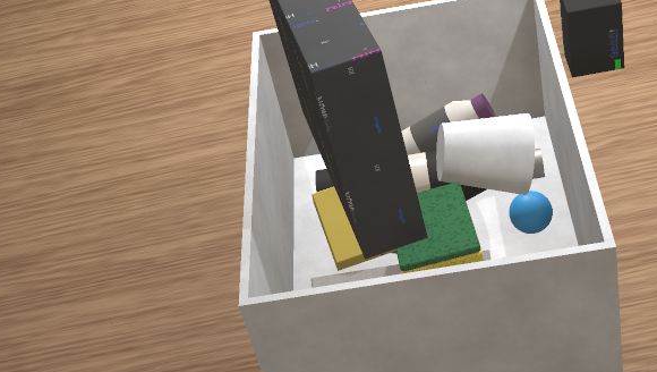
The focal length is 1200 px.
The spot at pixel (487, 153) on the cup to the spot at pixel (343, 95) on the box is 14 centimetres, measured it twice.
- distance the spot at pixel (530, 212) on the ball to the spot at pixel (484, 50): 15 centimetres.
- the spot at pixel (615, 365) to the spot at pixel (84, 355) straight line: 38 centimetres.
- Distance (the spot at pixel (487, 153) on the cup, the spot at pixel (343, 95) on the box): 14 centimetres.
